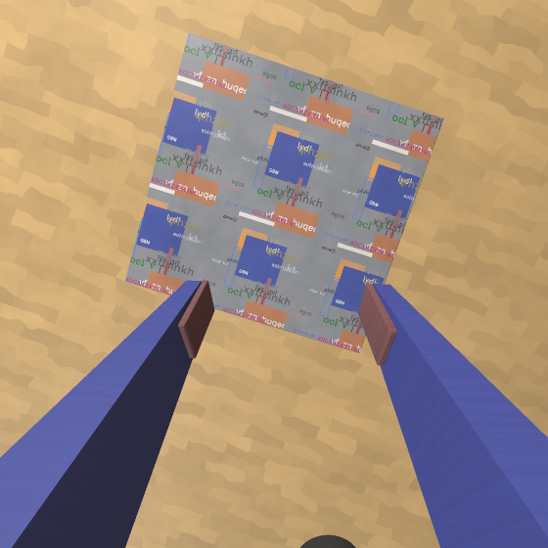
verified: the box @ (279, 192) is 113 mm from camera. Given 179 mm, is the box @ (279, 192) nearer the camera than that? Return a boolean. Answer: true
